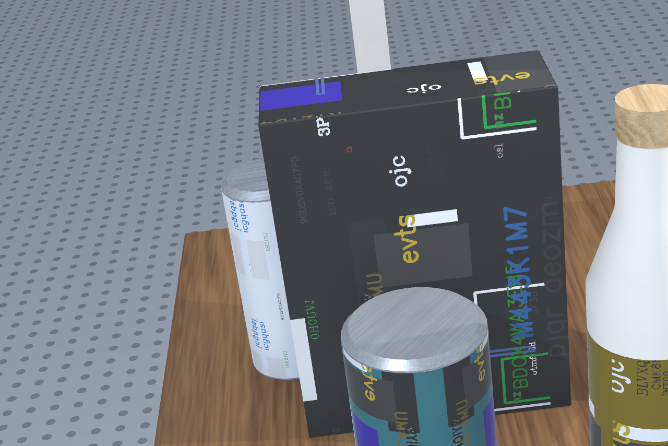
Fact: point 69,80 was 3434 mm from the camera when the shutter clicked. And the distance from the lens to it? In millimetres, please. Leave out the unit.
3434
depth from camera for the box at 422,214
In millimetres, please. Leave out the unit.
675
